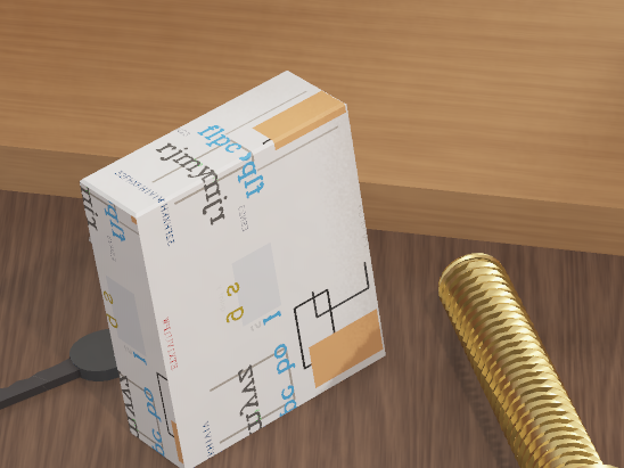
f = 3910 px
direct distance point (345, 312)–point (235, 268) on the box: 45 mm
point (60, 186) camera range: 1160 mm
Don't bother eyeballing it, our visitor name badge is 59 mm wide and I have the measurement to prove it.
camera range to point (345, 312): 1056 mm
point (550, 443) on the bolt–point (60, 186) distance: 226 mm
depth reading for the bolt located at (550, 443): 992 mm
